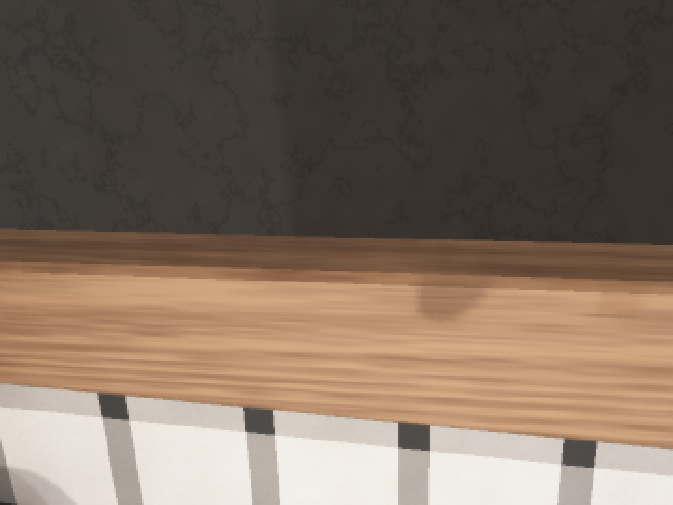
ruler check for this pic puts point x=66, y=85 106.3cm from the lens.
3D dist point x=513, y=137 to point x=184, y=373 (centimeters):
79
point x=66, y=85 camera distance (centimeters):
106.3
